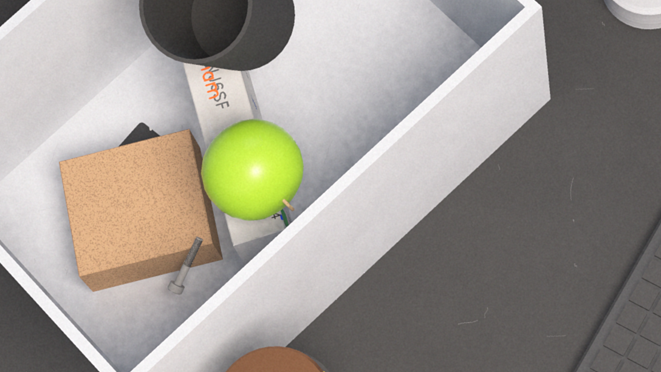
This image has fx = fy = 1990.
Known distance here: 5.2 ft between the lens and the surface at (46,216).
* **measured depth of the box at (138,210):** 5 ft
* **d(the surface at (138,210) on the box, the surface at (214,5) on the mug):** 0.6 ft
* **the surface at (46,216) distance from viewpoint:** 5.2 ft
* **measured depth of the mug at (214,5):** 4.9 ft
